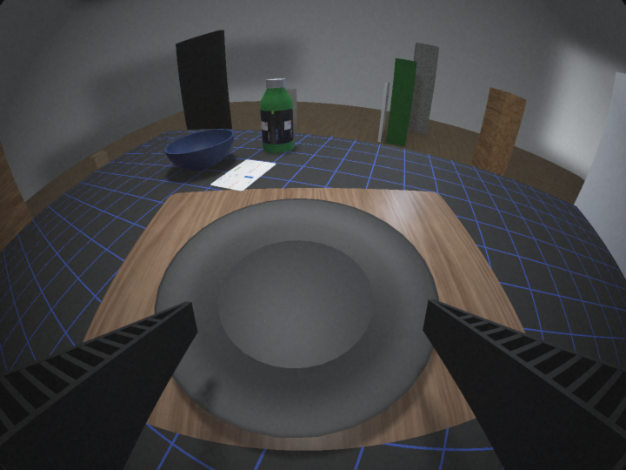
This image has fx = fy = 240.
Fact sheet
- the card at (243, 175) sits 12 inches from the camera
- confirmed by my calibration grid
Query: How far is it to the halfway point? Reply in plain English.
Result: That would be 6 inches.
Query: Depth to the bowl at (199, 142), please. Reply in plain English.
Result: Along the camera's viewing axis, the bowl at (199, 142) is 14.2 inches out.
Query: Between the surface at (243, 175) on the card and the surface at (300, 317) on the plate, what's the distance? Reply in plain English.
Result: From the surface at (243, 175) on the card to the surface at (300, 317) on the plate it is 8.7 inches.
